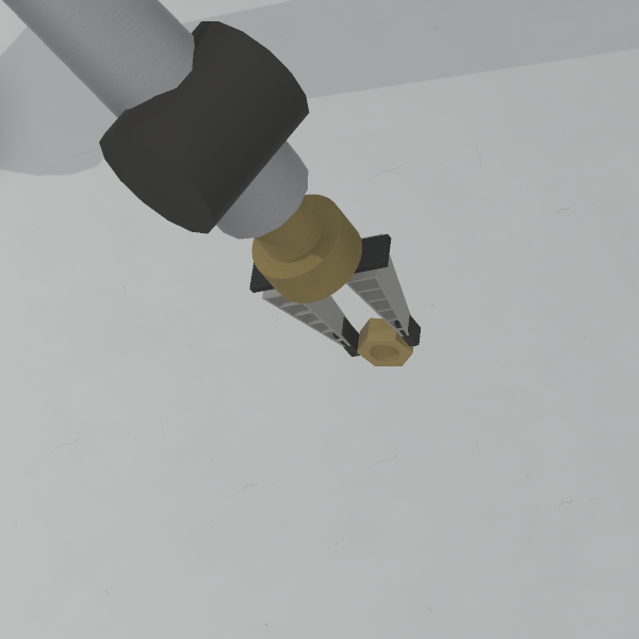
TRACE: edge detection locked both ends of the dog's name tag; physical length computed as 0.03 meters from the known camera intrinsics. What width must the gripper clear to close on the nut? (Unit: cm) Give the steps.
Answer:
Depth ≈ 161.2 cm
Edges: (362, 328), (402, 365)
Size in pixels = √((402 - 362)² + (365 - 328)²) = 54 px
Focal length ≈ 2460 px
True size = depth × size in pixels / focal length = 161.2 × 54 / 2460 = 3.5 cm
